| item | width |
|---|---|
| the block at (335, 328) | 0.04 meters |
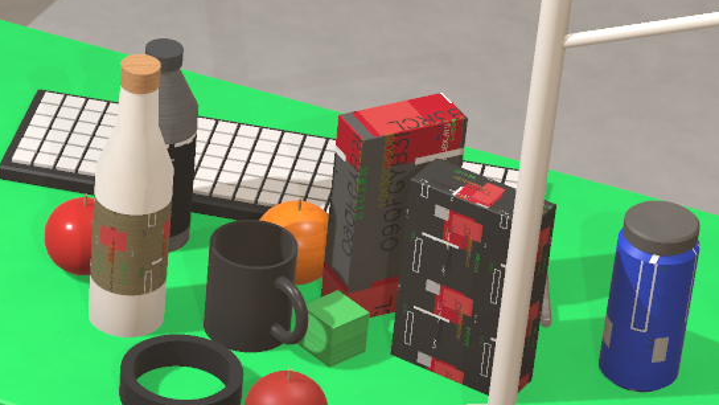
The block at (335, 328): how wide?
0.04 meters.

